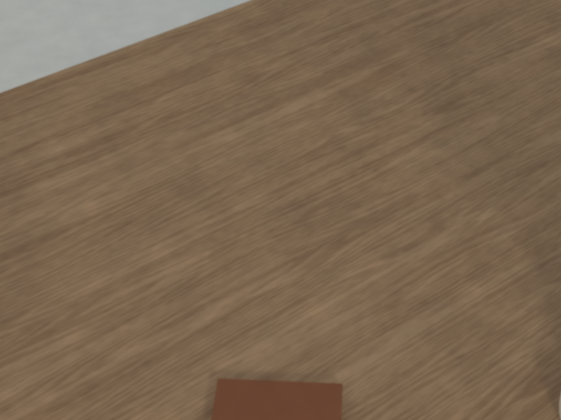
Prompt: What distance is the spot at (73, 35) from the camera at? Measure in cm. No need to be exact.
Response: 305 centimeters

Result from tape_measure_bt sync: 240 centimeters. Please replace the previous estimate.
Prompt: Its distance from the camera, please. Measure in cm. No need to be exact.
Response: 240 centimeters

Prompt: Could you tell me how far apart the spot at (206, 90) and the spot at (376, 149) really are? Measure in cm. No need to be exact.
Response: 18 centimeters

